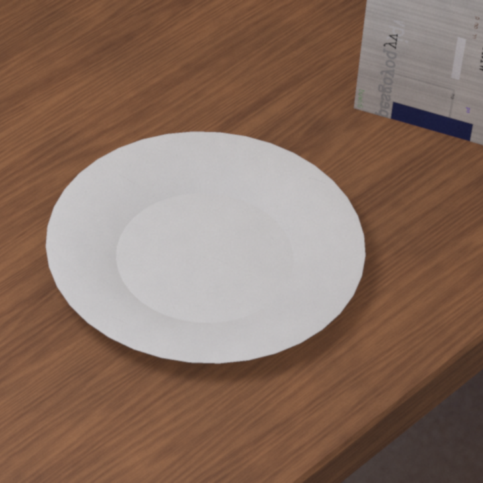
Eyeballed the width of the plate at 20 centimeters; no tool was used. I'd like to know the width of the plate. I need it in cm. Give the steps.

Depth ≈ 97.0 cm
Opposite edges: (46, 247), (364, 247)
Size in pixels = 364 − 46 = 318 px
Focal length ≈ 2000 px
True size = depth × size in pixels / focal length = 97.0 × 318 / 2000 = 15.4 cm
